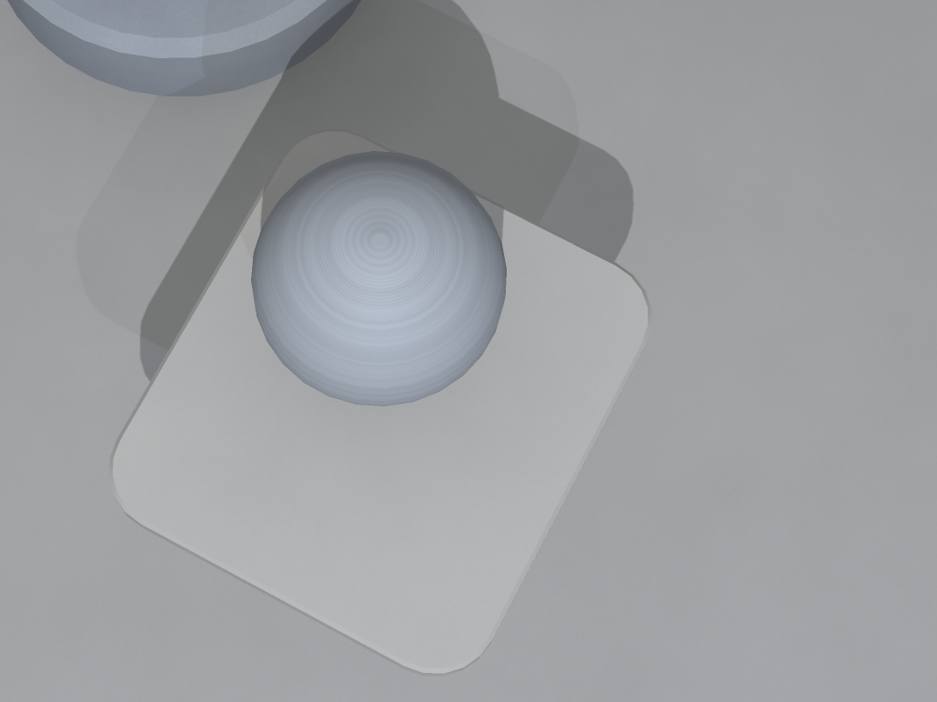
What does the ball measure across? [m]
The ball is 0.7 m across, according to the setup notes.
Roughly 0.055 m. The 0.7 m figure must have the wrong number or unit.

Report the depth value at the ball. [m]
0.439 m

